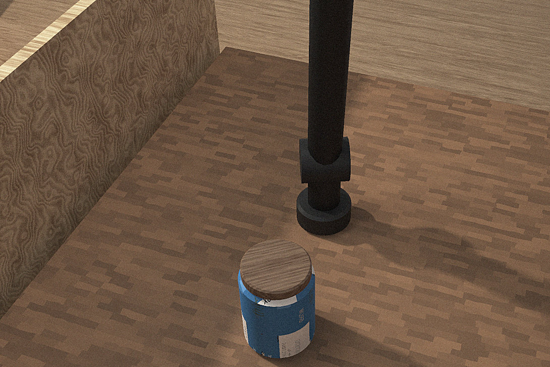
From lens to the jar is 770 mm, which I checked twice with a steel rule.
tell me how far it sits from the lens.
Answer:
770 mm
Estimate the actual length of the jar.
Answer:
roughly 142 mm
